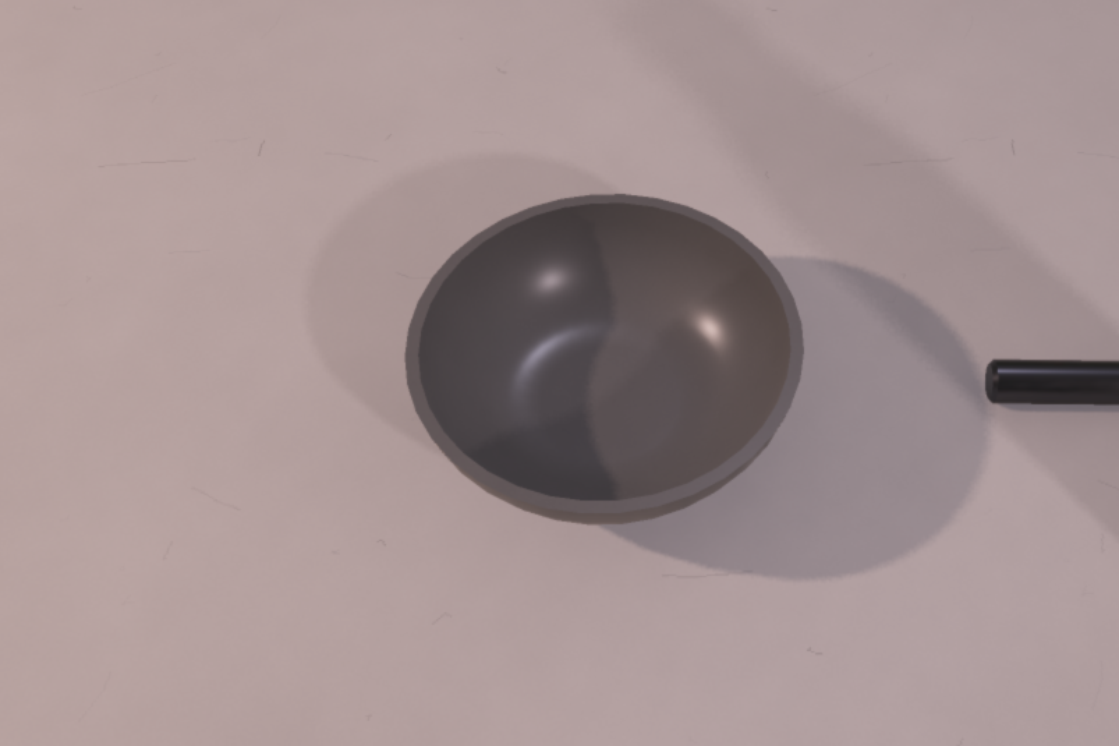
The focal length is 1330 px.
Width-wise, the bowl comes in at 0.088 meters.
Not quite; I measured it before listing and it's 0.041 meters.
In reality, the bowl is 0.041 meters wide.
